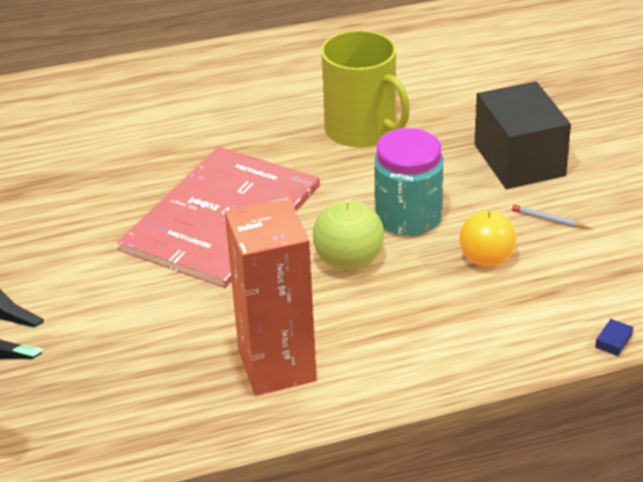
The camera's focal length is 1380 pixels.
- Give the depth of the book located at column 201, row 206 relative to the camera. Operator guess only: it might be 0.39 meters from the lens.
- about 1.59 meters
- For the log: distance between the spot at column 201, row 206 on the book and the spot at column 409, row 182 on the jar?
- about 0.25 meters
